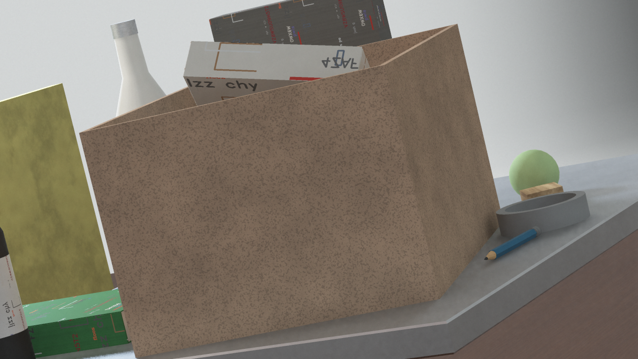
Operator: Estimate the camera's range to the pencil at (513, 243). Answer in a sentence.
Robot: The pencil at (513, 243) is at a depth of 225 centimetres.
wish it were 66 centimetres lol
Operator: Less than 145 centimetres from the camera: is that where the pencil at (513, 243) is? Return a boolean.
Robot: False
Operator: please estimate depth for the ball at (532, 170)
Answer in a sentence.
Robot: The ball at (532, 170) sits 253 centimetres from the camera.
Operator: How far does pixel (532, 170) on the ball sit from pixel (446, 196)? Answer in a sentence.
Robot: Pixel (532, 170) on the ball and pixel (446, 196) are 36 centimetres apart.
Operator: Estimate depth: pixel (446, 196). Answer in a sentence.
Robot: The camera sees pixel (446, 196) at a depth of 219 centimetres.
